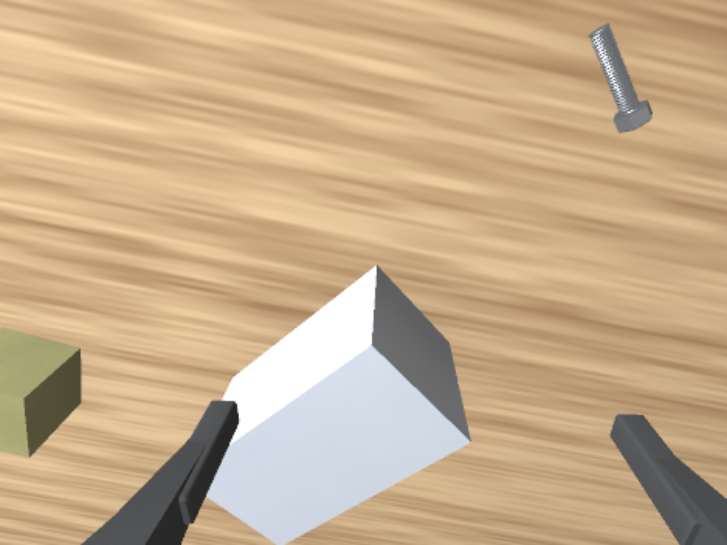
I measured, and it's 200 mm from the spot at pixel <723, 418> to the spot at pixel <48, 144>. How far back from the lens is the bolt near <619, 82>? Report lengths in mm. 87 mm.
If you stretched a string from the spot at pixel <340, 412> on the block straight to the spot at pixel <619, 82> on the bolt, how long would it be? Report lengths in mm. 87 mm.
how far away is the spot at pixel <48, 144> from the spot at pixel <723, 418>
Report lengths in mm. 200 mm.
